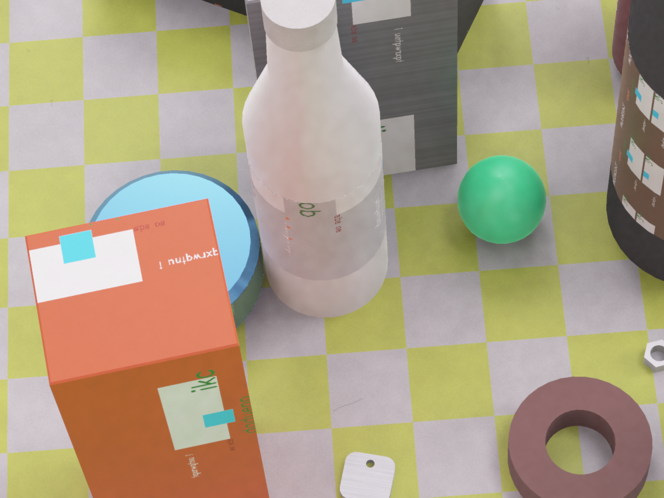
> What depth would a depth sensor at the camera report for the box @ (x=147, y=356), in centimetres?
Approx. 84.5 centimetres
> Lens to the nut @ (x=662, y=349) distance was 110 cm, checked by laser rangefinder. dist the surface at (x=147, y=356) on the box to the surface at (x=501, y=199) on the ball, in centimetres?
Approx. 28.5 centimetres
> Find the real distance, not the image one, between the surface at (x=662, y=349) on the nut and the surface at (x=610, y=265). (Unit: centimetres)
Approx. 5.3 centimetres
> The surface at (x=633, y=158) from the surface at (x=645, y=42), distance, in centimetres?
Approx. 9.4 centimetres
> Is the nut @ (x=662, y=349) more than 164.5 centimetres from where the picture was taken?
No
